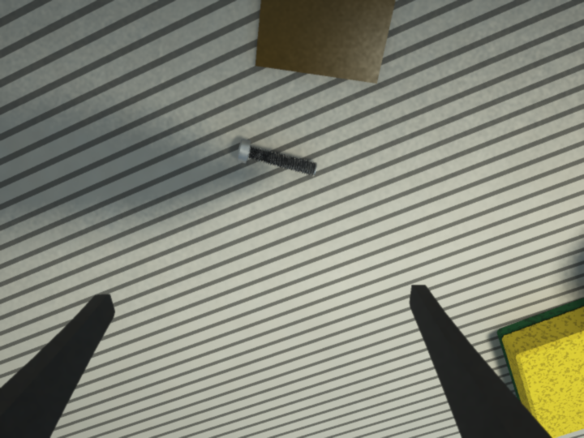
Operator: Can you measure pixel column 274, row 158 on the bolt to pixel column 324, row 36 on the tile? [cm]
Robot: 6.4 cm
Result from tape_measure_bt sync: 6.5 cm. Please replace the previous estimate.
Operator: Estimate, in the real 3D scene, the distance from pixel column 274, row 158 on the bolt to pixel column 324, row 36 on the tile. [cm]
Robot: 6.5 cm
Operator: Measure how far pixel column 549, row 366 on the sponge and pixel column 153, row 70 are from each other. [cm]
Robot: 31.1 cm
